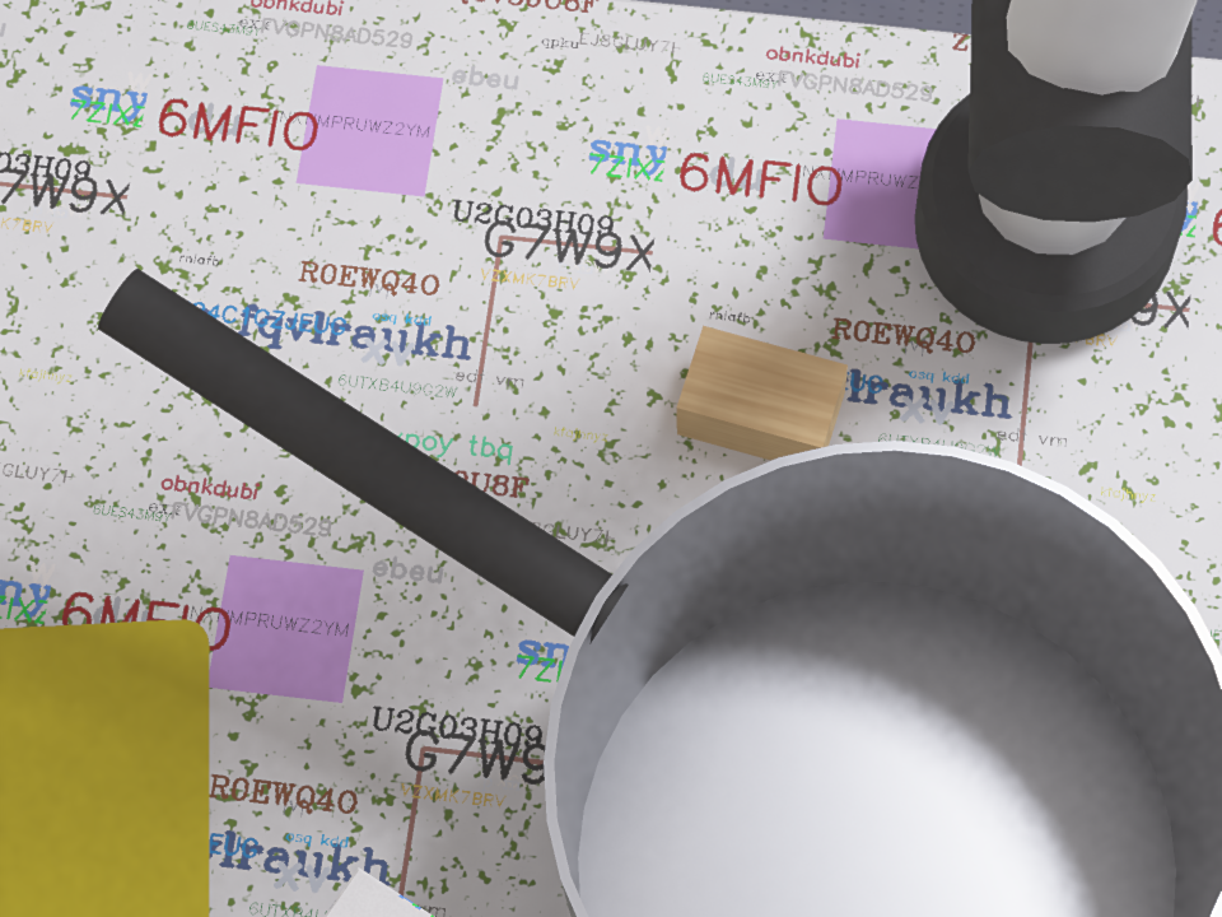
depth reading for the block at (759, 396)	1095 mm
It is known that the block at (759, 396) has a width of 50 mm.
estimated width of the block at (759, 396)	50 mm
